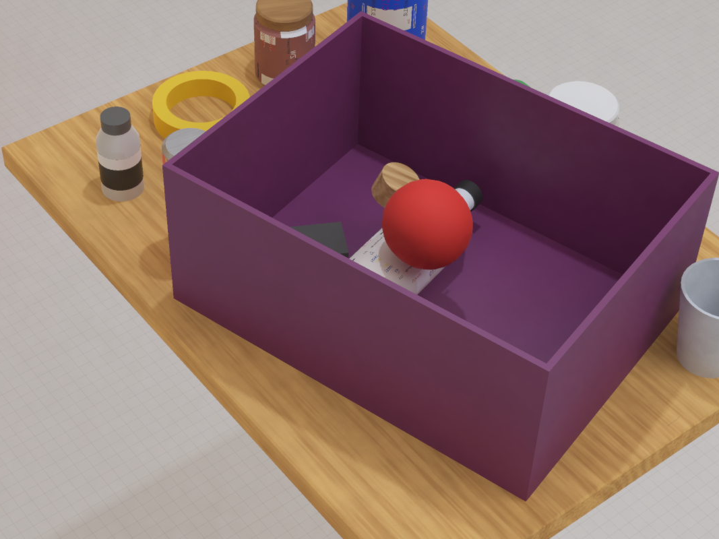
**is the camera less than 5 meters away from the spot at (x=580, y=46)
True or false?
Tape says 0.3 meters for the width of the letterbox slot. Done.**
true

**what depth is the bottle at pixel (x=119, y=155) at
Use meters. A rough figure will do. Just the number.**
1.5

